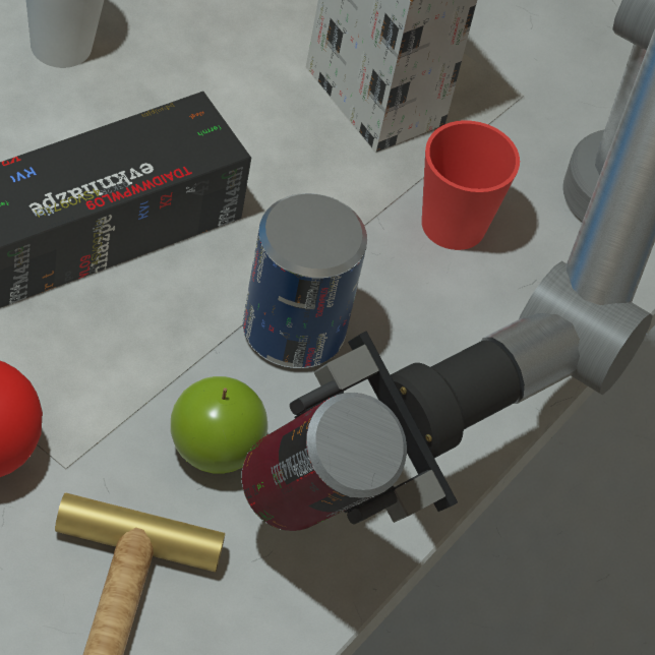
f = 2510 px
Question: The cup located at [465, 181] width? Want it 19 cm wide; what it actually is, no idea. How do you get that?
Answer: Depth ≈ 178.6 cm
Edges: (424, 165), (501, 203)
Apparent span = √((501 − 424)² + (203 − 165)²) = 86 px
True span = depth × apparent span / focal length = 178.6 × 86 / 2510 = 6.1 cm
